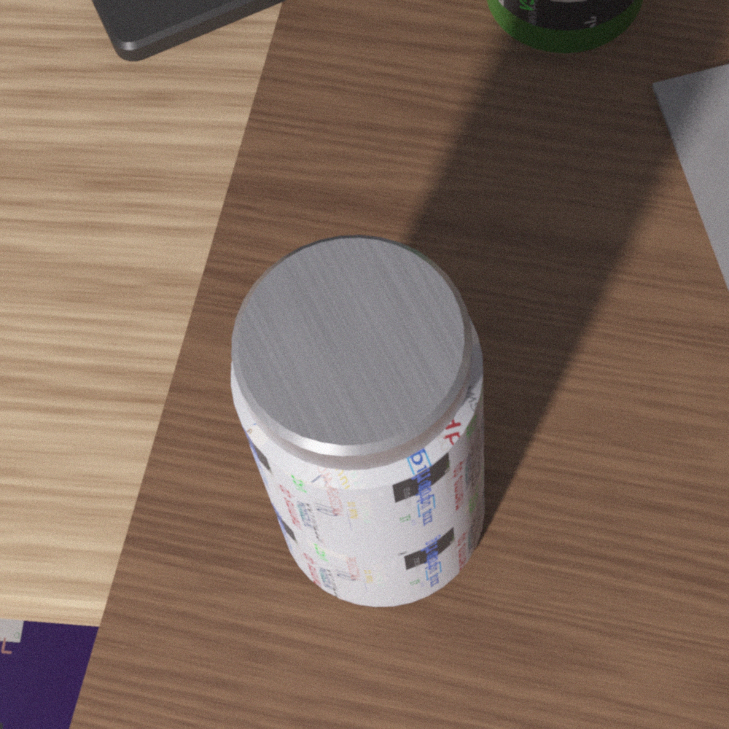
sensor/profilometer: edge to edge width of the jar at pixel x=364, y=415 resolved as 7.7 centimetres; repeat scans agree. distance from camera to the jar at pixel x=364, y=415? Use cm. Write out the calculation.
Physical span = 7.7 cm (from the question)
Endpoints: (241, 422), (482, 419)
Span in pixels = √((482 − 241)² + (422 − 419)²) = 241 px
Focal length ≈ 1670 px
Depth = focal length × physical span ÷ span in pixels = 1670 × 7.7 ÷ 241 = 53.4 cm
